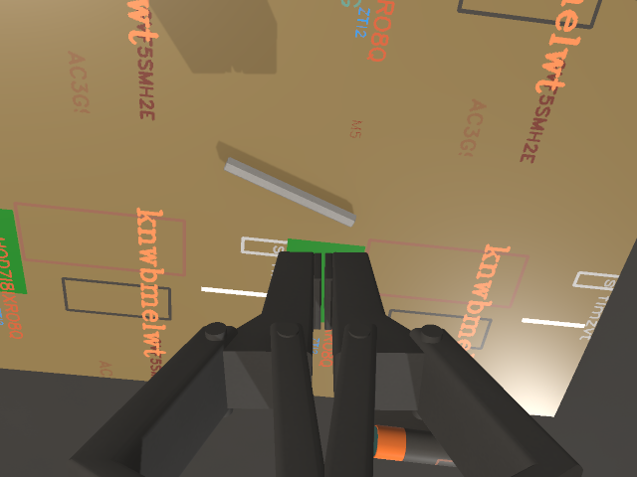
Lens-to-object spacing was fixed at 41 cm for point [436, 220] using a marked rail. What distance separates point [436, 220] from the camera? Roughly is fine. 41 cm
